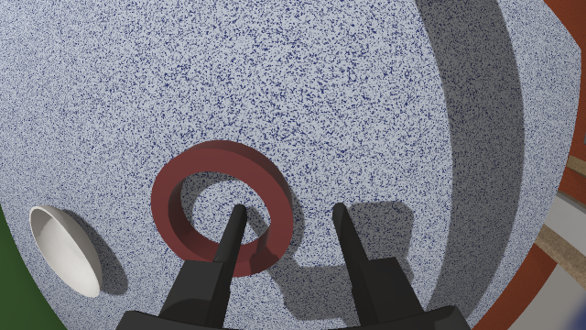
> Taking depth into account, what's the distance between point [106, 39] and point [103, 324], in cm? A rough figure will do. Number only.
47
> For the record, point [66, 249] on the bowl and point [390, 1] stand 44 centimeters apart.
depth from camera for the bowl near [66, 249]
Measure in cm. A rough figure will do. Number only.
19
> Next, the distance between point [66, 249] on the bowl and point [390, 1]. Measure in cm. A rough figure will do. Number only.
44
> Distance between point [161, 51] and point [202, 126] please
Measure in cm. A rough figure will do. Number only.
7
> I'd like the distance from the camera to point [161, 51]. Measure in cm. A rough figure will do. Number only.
13
